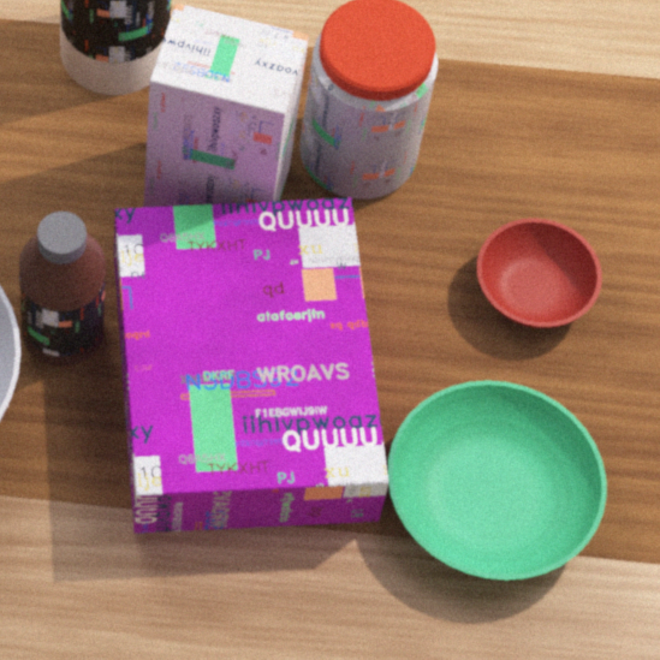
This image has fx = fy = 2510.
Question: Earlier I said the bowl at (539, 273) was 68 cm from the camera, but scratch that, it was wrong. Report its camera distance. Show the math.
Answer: Real span ≈ 7.8 cm
Endpoints: (496, 229), (581, 314)
Span in pixels = √((581 - 496)² + (314 - 229)²) = 120 px
Distance = focal length × real span / span in pixels = 2510 × 7.8 / 120 = 163.2 cm
